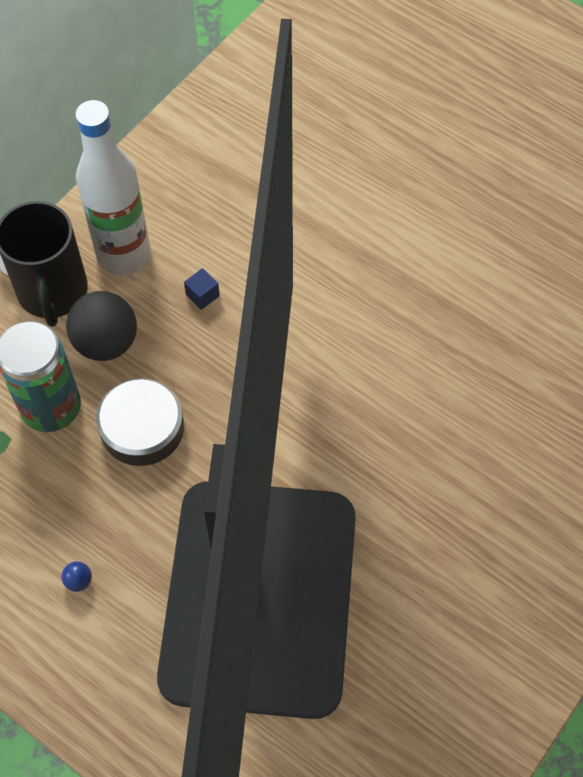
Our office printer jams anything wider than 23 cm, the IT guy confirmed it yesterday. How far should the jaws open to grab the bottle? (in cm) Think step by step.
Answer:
Depth ≈ 121.0 cm
Edges: (79, 195), (138, 180)
Apparent size = √((138 − 79)² + (195 − 180)²) = 61 px
Focal length ≈ 1220 px
True size = depth × apparent size / focal length = 121.0 × 61 / 1220 = 6.0 cm
